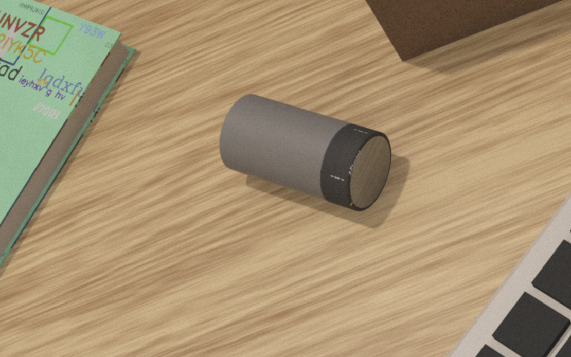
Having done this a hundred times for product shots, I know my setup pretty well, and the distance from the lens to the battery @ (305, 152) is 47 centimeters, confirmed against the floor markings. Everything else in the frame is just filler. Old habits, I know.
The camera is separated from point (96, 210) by 52.3 centimeters.
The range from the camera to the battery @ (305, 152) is 47 centimeters.
